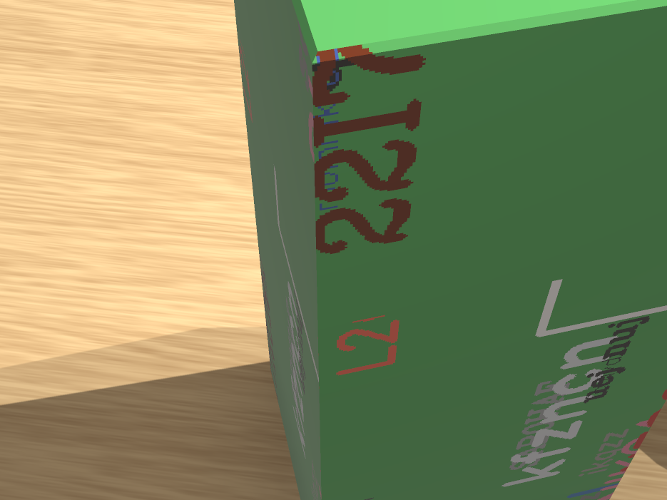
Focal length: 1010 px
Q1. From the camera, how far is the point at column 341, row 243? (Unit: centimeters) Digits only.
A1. 13.3

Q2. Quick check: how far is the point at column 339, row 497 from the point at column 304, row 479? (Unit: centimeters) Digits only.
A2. 3.6

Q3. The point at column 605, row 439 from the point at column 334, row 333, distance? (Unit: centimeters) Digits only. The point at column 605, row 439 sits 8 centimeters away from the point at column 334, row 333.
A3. 8

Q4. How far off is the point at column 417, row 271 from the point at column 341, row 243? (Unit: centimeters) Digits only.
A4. 1.4

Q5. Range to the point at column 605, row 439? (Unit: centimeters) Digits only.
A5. 19.4

